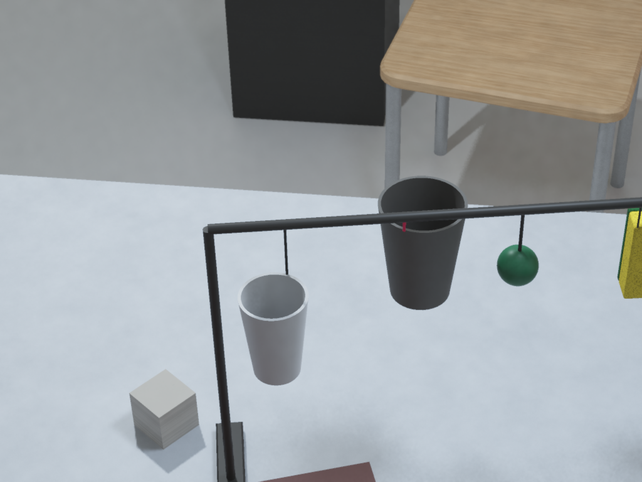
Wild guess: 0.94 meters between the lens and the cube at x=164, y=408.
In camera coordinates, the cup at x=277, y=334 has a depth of 1.33 meters.
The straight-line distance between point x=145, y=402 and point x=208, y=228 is 0.34 meters.
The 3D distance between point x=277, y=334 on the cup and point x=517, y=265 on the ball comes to 0.23 meters.
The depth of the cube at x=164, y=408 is 1.57 meters.
